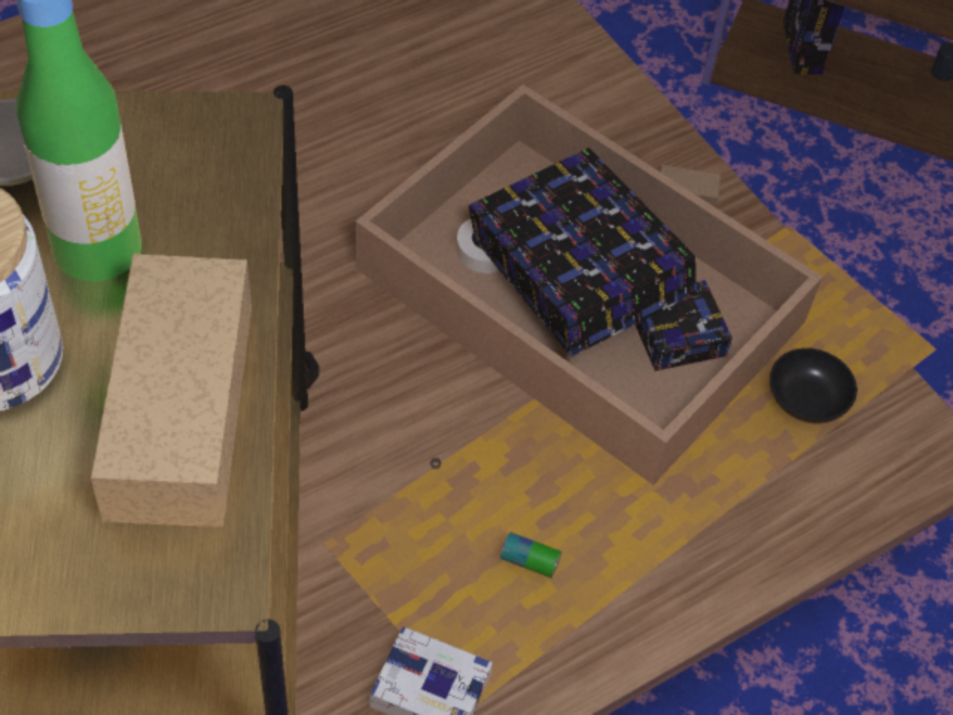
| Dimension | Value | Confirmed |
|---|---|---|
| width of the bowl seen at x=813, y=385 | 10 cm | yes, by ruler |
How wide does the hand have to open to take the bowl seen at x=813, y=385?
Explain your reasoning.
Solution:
Real size = 10.0 cm, as given
There's nothing to calculate: the width is 10.0 cm.
